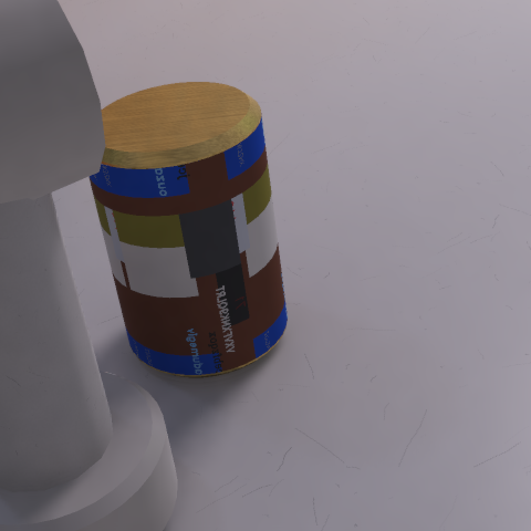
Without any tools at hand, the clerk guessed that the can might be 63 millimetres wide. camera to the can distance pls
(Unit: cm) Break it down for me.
Real size ≈ 7.1 cm
Opposite edges: (106, 241), (275, 219)
Size in the image = √((275 - 106)² + (241 - 219)²) = 170 px
Focal length ≈ 940 px
Depth = focal length · real size / size in the image = 940 · 7.1 / 170 = 39.3 cm
